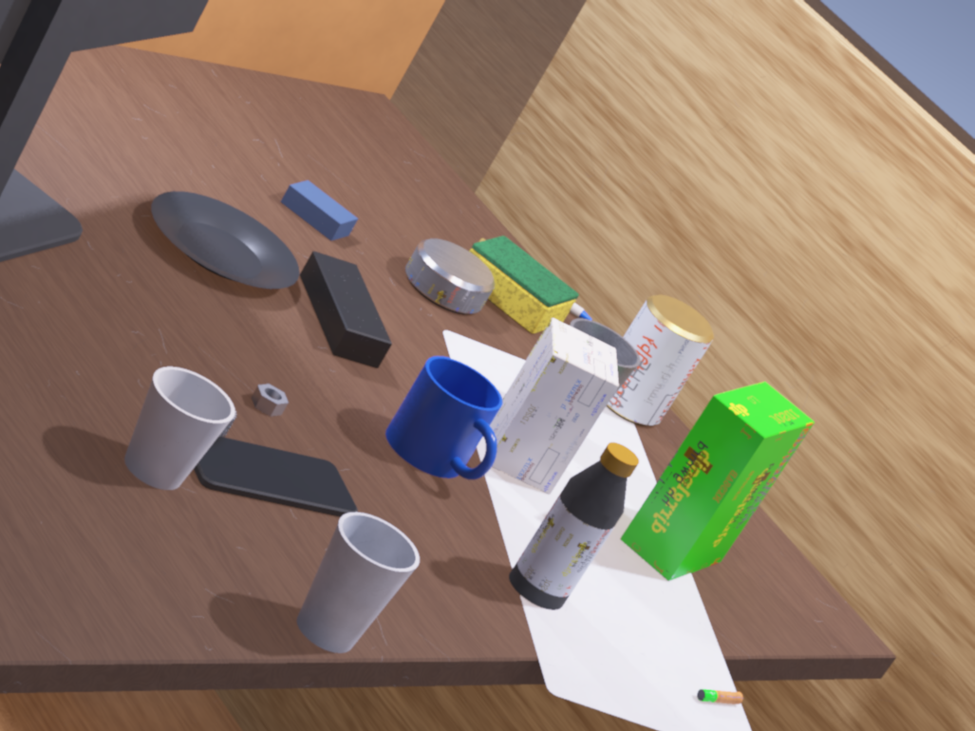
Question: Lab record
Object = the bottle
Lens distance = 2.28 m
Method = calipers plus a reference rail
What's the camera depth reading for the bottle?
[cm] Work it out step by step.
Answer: Distance = 228.0 cm (as stated)
There's nothing to calculate: the depth is 228.0 cm.
